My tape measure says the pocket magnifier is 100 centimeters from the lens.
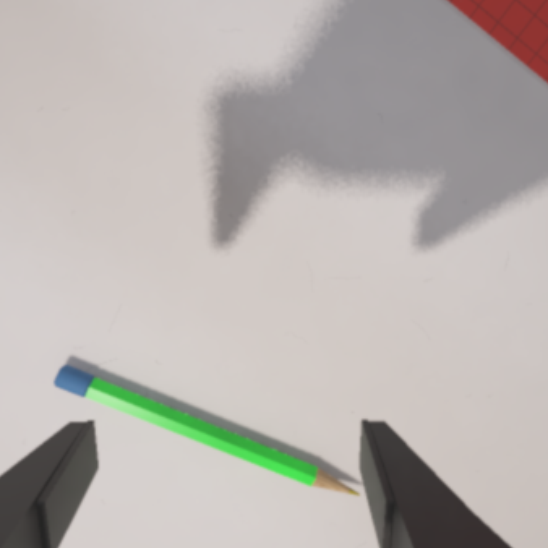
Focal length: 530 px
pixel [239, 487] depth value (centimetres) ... 22.6
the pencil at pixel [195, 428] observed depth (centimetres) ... 20.9
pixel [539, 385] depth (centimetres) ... 21.2
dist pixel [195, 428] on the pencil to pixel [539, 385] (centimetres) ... 13.8
